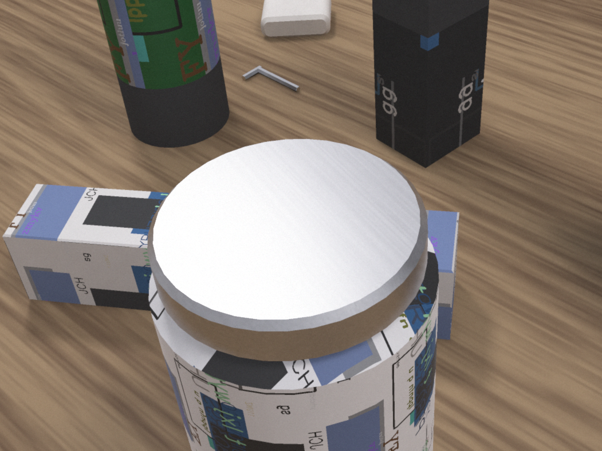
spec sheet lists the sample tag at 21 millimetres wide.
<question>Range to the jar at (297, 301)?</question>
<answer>I'd estimate 206 millimetres.</answer>
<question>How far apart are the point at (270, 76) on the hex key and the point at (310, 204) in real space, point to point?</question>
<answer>I get 319 millimetres.</answer>
